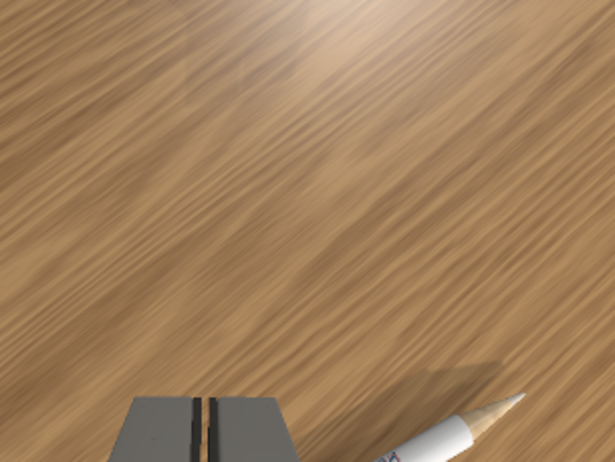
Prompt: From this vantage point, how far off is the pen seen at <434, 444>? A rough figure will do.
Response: 22 cm.

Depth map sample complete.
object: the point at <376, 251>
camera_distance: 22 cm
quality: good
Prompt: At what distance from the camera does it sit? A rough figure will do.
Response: 22 cm.

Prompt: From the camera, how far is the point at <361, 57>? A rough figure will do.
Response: 22 cm.

